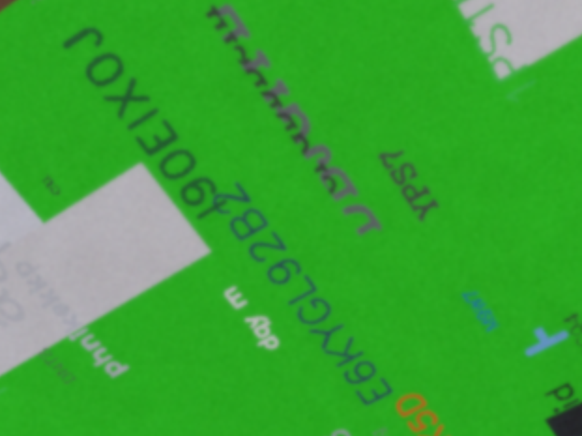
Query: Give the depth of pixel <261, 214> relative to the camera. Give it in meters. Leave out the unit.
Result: 0.107
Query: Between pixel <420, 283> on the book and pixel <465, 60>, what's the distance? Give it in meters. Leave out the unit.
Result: 0.026
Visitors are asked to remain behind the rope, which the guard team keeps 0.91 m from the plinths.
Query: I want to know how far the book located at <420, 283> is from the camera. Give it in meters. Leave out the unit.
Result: 0.109
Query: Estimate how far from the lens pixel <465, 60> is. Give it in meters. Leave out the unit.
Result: 0.098
